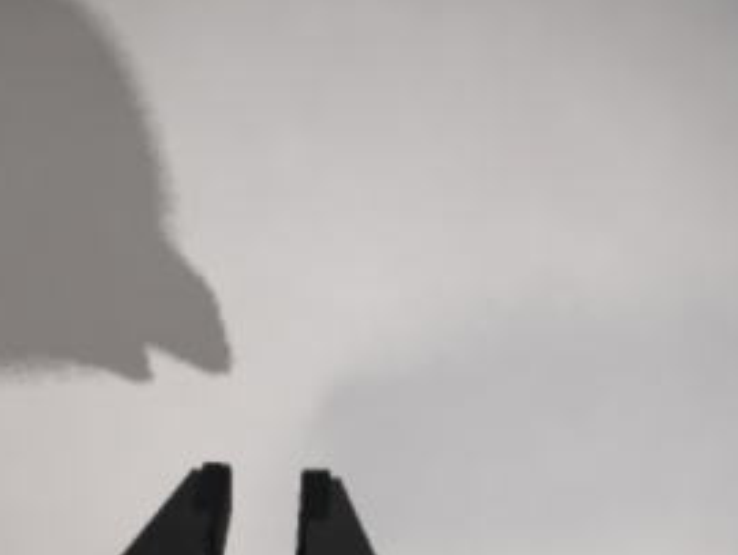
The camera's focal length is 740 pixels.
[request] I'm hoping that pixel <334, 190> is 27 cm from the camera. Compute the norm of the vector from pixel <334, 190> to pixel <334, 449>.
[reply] Approx. 7.3 cm
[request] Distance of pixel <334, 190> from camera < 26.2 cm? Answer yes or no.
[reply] Yes
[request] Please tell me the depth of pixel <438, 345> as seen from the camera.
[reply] Approx. 20.4 cm
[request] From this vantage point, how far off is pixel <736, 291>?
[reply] Approx. 23.4 cm
